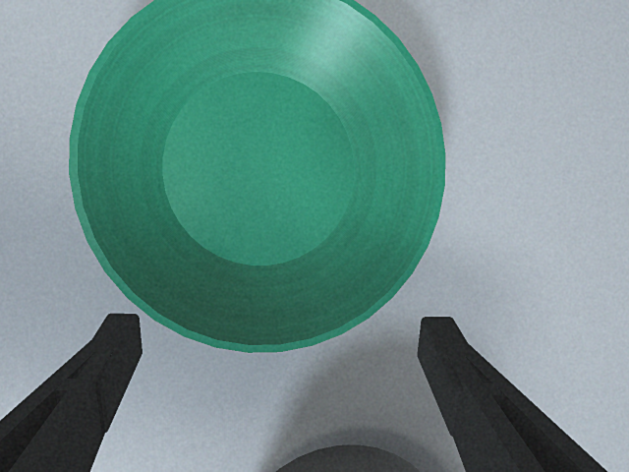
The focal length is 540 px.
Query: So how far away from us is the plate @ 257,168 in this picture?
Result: About 22.5 cm.
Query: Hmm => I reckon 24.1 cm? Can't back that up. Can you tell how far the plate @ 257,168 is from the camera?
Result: About 22.5 cm.
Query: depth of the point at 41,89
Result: About 20.8 cm.
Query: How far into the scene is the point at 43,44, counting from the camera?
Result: About 20.8 cm.
